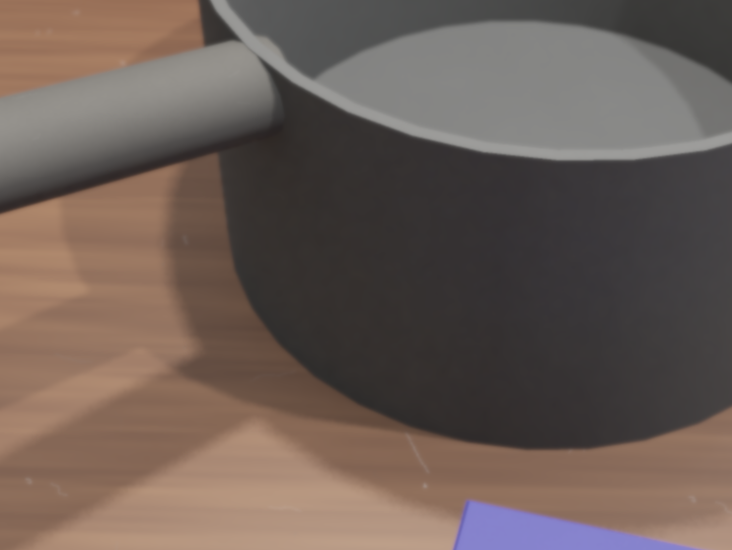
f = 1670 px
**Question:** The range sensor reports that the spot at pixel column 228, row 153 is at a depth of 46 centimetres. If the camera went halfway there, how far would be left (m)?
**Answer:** 0.23

